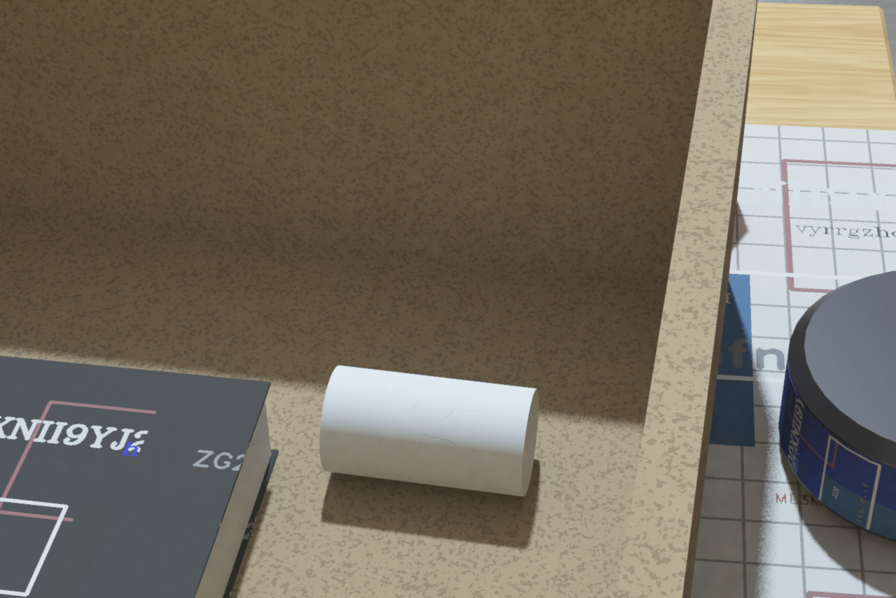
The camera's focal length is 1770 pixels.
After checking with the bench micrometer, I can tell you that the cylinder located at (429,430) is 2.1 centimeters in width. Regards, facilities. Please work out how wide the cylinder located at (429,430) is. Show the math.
True size ≈ 2.1 cm (as stated)
No estimate is needed, so the answer is 2.1 cm.
